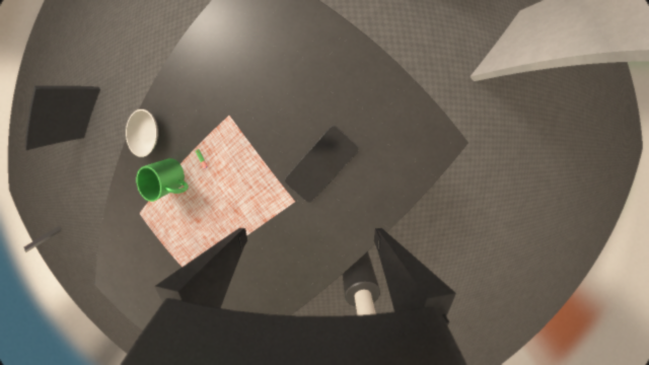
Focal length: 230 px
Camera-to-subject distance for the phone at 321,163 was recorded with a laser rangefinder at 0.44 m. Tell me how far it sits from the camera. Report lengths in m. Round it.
0.44 m
